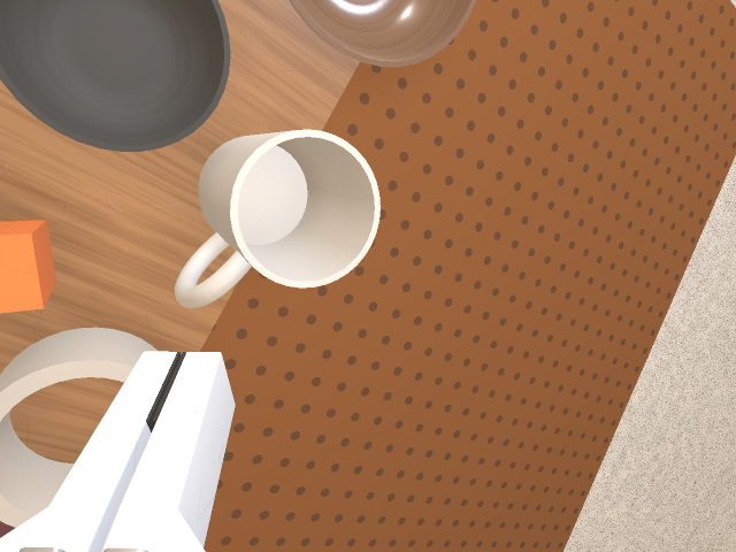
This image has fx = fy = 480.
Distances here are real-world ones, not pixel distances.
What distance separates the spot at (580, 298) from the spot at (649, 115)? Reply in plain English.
Around 176 millimeters.
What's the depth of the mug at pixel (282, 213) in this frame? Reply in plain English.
296 millimeters, roughly.
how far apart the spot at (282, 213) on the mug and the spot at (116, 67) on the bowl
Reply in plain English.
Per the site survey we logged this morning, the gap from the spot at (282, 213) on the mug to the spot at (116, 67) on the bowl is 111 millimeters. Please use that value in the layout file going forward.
111 millimeters
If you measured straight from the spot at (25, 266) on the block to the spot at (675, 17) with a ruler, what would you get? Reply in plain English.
I get 504 millimeters.
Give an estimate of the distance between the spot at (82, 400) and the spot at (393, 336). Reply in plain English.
I get 200 millimeters.
